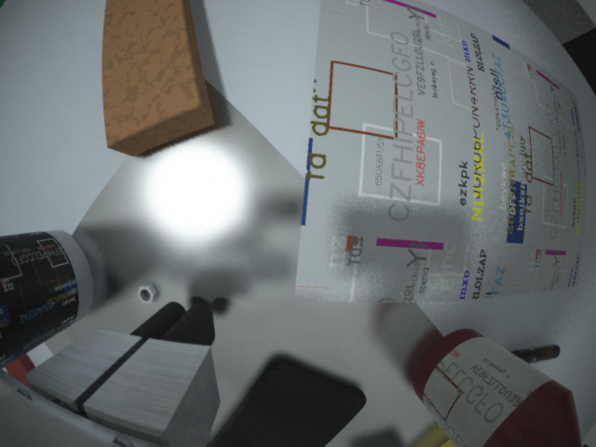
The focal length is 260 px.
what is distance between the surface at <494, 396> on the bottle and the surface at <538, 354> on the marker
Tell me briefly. About 14 centimetres apart.
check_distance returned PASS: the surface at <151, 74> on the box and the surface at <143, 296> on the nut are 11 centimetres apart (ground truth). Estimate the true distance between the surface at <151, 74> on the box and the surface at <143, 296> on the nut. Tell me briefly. 11 centimetres
